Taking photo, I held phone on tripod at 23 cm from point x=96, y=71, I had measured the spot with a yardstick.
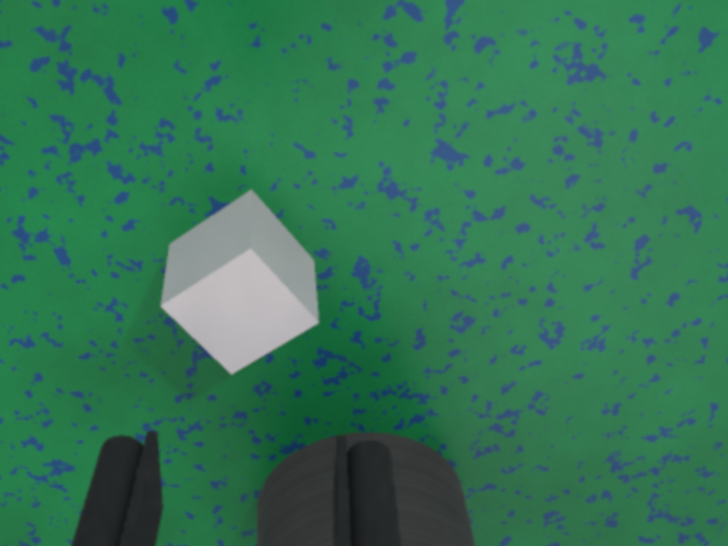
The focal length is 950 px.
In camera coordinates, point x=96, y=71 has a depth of 23 cm.
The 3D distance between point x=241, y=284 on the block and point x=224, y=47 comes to 5.8 cm.
